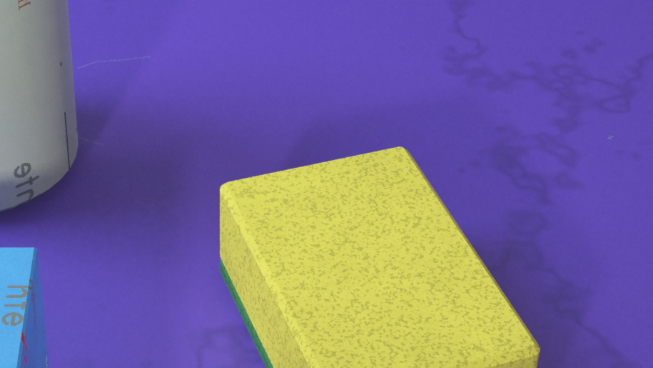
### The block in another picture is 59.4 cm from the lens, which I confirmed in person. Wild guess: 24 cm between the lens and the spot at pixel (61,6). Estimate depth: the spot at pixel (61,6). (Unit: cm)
Roughly 52.2 cm

